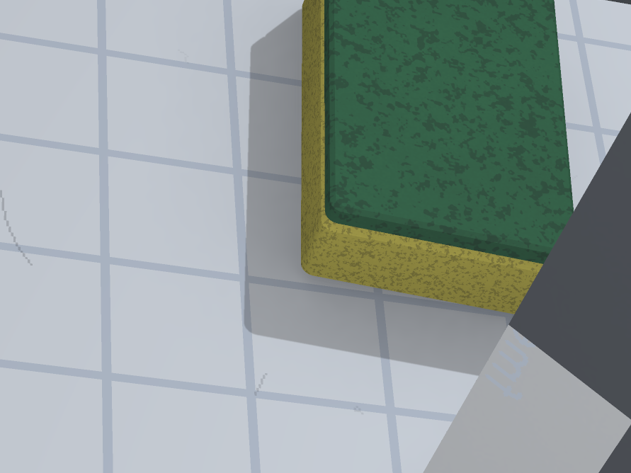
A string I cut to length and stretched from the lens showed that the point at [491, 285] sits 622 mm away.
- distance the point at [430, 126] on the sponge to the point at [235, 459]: 107 mm
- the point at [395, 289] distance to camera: 624 mm
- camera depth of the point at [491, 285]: 622 mm
